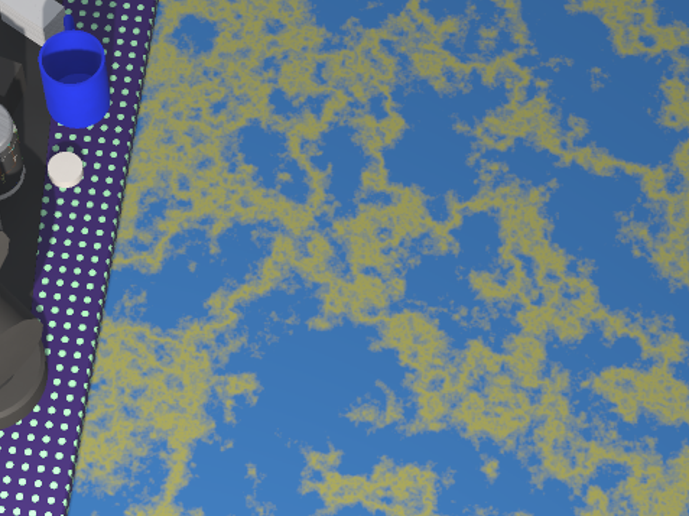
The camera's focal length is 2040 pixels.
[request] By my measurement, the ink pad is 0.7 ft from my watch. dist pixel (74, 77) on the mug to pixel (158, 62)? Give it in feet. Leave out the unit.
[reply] 2.6
